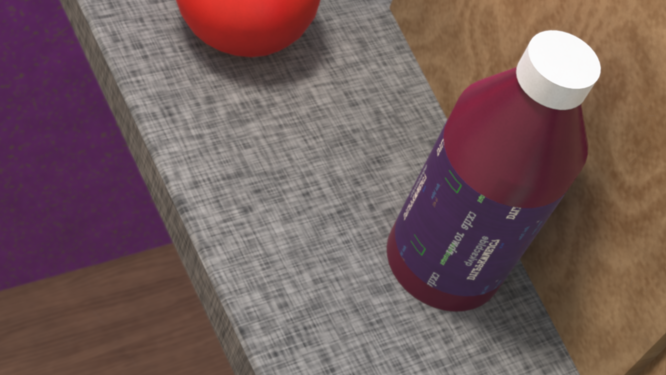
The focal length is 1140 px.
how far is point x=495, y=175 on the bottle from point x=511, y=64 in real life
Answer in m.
0.11m
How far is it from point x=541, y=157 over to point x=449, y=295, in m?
0.1m
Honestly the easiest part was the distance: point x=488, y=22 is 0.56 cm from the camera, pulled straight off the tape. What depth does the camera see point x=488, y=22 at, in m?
0.56 cm can't be right. It looks like about 0.56m.
